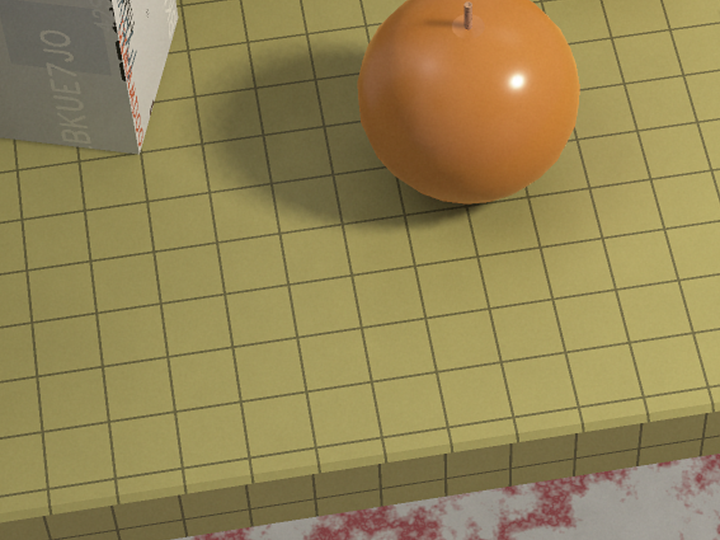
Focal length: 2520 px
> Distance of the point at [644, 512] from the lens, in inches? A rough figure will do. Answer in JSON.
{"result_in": 67}
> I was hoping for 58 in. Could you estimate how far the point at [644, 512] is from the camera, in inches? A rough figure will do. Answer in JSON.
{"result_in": 67}
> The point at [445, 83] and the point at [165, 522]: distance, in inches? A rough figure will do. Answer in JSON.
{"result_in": 6}
